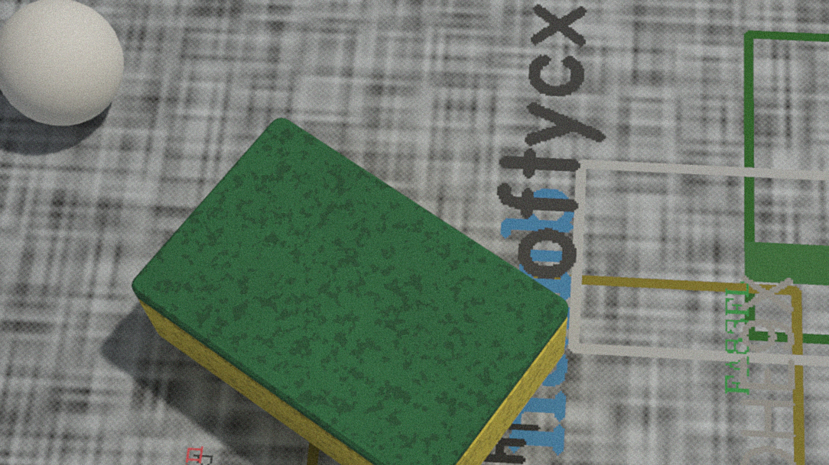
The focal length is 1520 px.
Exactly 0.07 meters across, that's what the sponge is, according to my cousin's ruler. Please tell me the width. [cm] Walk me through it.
Physical size = 7.0 cm (your figure)
No estimate is needed, so the answer is 7.0 cm.
